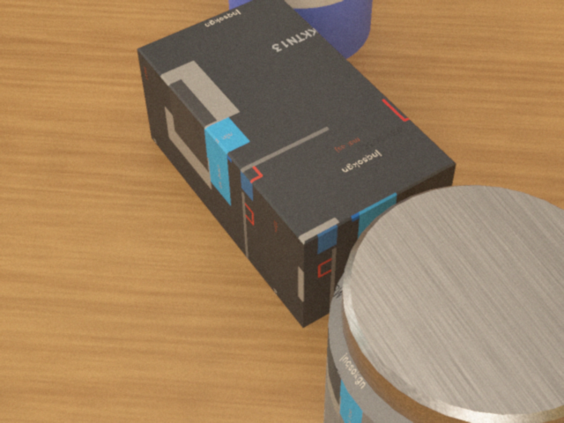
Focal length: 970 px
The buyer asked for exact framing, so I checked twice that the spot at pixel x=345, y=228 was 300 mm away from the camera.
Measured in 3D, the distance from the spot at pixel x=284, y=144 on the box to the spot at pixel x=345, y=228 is 38 mm.
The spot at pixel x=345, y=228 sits 300 mm from the camera.
